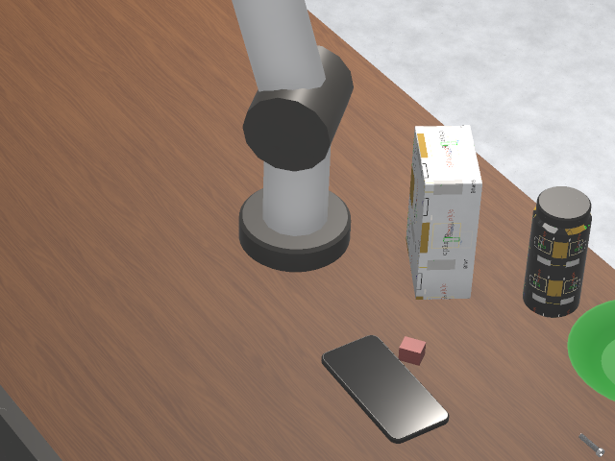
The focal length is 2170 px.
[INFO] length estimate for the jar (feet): 0.5
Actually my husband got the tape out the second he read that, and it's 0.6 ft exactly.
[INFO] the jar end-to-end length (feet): 0.6
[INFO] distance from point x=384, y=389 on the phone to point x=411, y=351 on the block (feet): 0.2
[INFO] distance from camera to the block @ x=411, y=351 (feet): 9.2
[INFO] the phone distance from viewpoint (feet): 9.1
